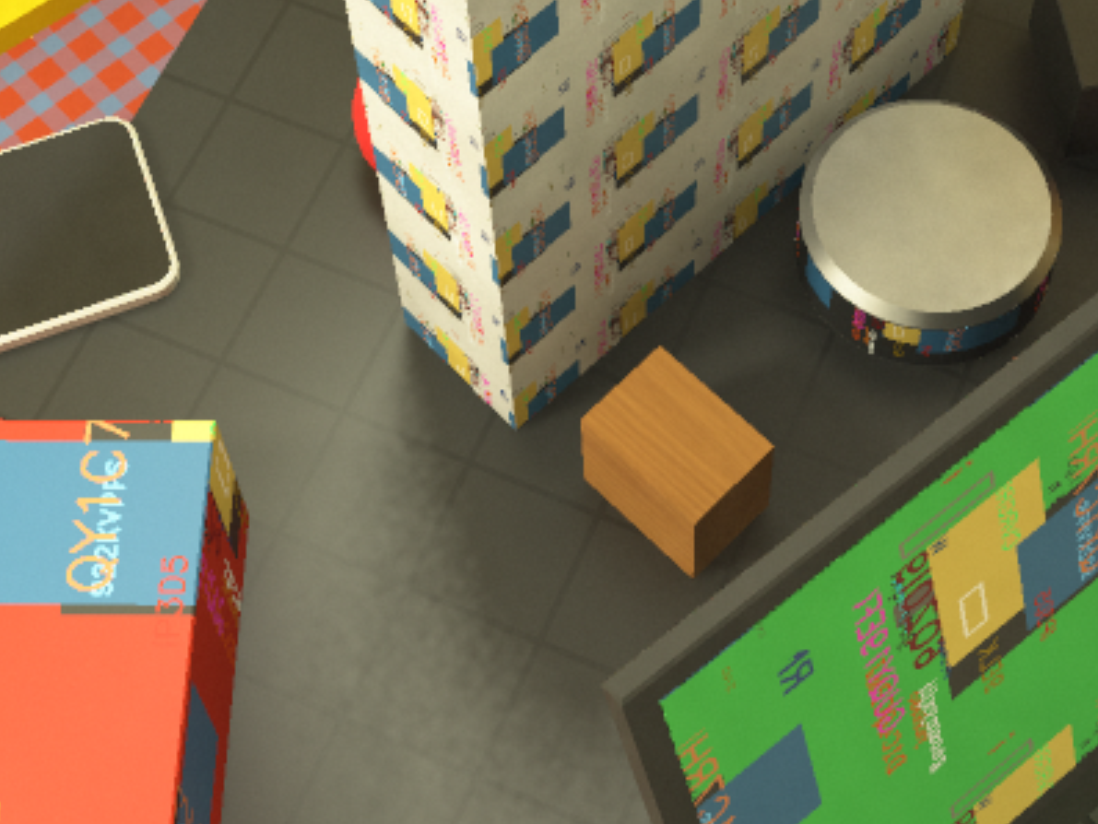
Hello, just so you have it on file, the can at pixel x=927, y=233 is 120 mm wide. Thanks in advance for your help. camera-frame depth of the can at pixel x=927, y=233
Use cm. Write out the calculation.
Physical size = 12.0 cm (your figure)
Edge pixels: (797, 233), (1060, 233)
Size in pixels = 1060 - 797 = 263 px
Focal length ≈ 2560 px
Depth = focal length · physical size / size in pixels = 2560 · 12.0 / 263 = 116.8 cm
